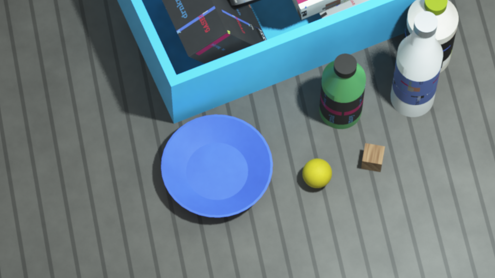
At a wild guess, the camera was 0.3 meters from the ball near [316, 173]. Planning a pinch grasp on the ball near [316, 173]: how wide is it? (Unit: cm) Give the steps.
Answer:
Distance from the camera ≈ 269.4 cm
Edges: (302, 173), (331, 173)
Span in the image = 331 - 302 = 29 px
Focal length ≈ 2020 px
True span = distance from the camera × span in the image / focal length = 269.4 × 29 / 2020 = 3.9 cm
